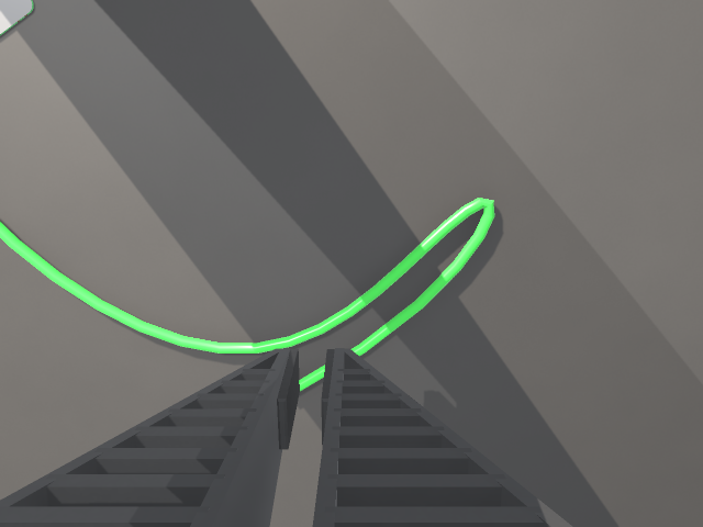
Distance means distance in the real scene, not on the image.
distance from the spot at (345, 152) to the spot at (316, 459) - 0.133 m.
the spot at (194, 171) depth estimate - 0.185 m.
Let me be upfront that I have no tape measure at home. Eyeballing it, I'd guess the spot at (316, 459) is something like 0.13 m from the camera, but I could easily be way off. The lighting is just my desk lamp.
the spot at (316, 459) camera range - 0.218 m.
